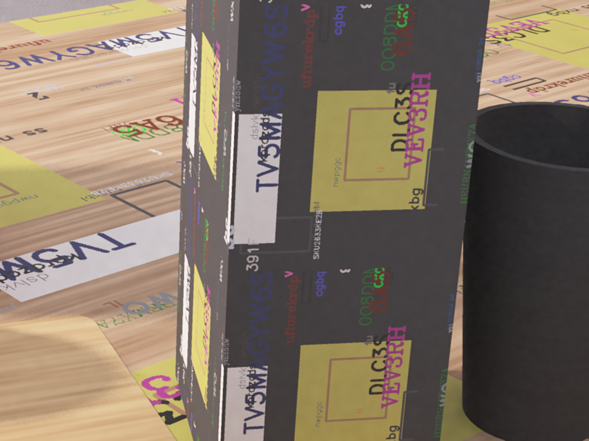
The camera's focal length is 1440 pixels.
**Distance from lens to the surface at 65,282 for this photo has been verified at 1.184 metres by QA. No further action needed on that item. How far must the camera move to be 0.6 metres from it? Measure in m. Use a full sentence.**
That comes to 0.584 metres.

